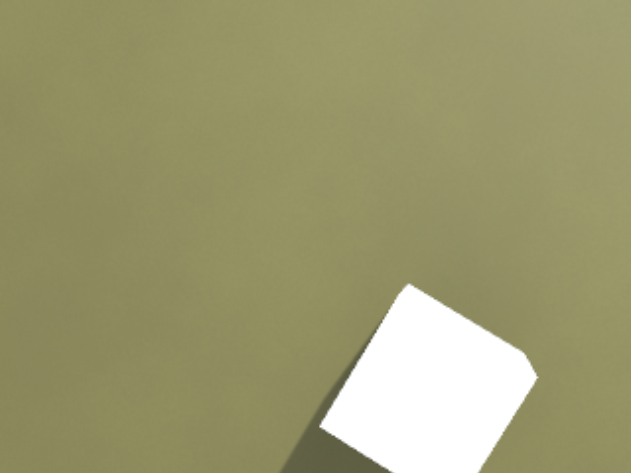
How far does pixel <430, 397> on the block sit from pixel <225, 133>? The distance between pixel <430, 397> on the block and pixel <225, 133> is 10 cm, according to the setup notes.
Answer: 10 cm.
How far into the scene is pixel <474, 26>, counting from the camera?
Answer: ~23 cm.
